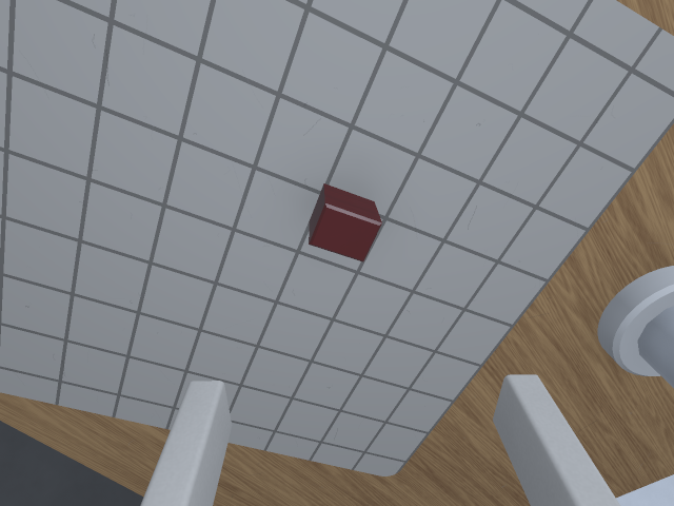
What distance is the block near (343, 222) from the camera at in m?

About 0.21 meters

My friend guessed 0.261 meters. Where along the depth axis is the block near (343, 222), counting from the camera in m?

About 0.21 meters

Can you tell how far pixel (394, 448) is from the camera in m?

About 0.358 meters

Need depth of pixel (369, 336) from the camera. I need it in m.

About 0.294 meters

